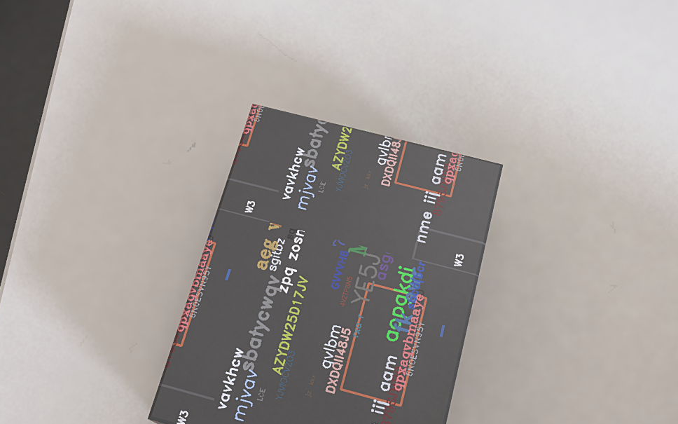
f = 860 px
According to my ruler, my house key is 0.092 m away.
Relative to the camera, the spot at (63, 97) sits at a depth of 0.258 m.
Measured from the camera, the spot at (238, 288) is 0.207 m away.
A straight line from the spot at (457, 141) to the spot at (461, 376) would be 0.069 m long.
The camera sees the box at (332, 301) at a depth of 0.206 m.
